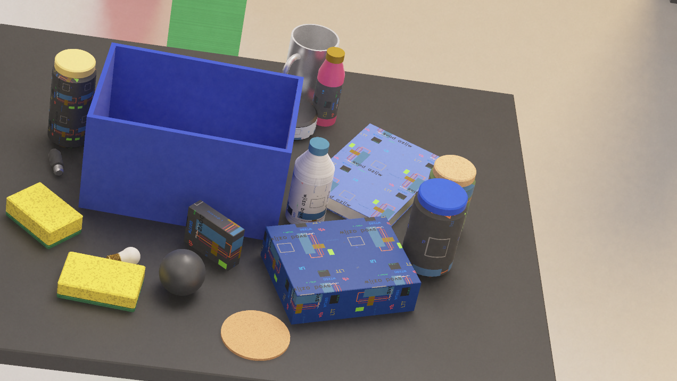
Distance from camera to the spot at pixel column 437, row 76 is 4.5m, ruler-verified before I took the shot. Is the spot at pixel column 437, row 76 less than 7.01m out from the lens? Yes.
